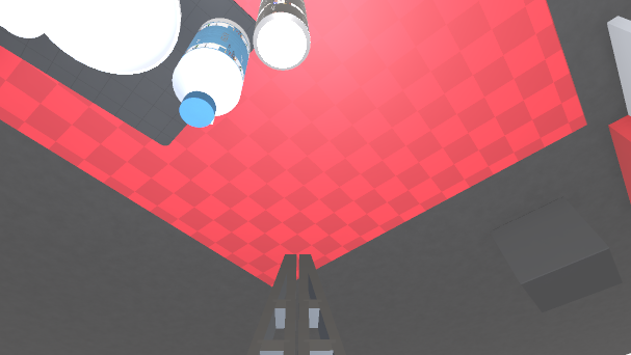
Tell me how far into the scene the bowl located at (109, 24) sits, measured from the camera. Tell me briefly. Depth: 16.5 inches.
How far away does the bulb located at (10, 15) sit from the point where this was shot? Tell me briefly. Approximately 14.6 inches.
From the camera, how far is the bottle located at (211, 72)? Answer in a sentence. The bottle located at (211, 72) sits about 13 inches away.
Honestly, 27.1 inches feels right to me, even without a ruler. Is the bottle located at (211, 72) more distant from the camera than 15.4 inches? no
